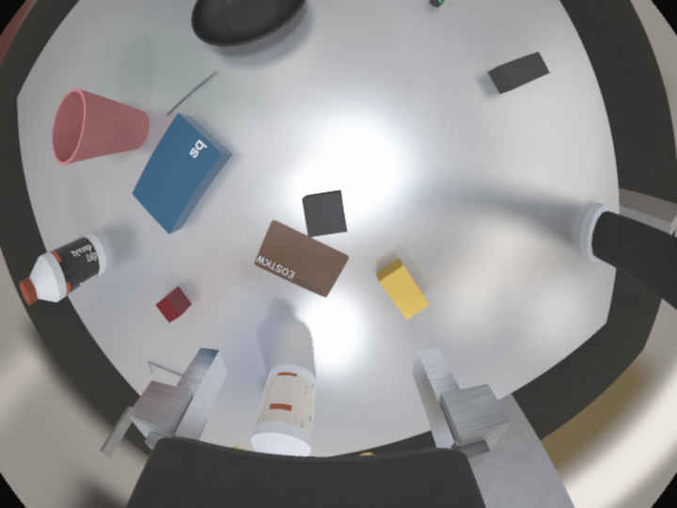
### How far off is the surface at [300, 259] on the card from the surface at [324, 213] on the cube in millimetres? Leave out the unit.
68

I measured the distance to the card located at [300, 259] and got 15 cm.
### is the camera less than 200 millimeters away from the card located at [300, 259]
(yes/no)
yes

